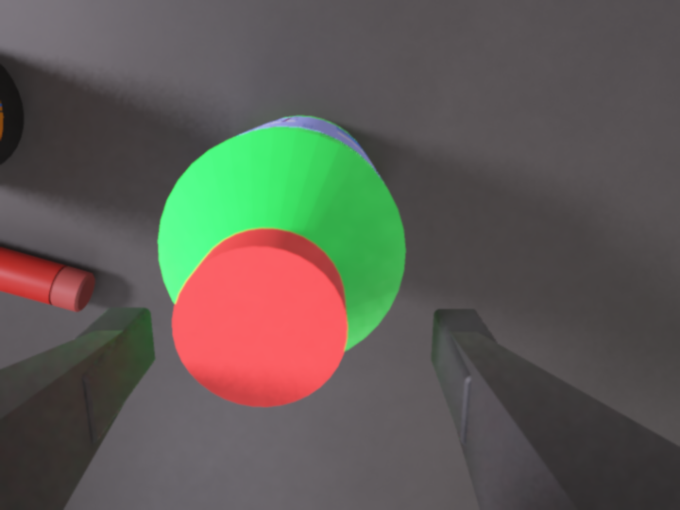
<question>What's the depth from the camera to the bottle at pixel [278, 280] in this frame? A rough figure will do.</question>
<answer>0.09 m</answer>
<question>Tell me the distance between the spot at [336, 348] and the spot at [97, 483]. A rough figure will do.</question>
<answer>0.24 m</answer>
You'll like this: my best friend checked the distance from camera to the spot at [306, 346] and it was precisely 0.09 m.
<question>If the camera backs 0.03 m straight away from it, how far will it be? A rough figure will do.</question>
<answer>0.12 m</answer>
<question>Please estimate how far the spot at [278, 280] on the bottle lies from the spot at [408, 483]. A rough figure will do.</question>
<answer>0.22 m</answer>
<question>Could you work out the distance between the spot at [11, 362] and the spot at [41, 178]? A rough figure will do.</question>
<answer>0.09 m</answer>
